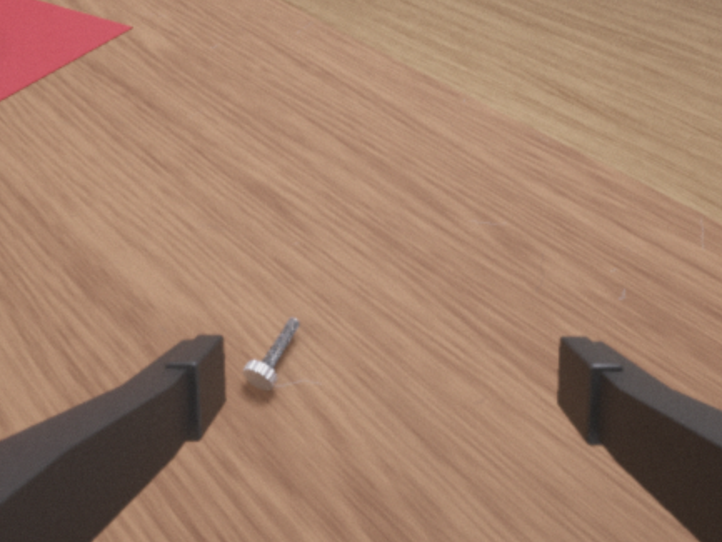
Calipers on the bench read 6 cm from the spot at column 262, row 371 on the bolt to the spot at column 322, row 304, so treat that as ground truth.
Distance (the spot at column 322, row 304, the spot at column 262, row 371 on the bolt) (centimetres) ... 6
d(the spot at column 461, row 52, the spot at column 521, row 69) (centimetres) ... 25
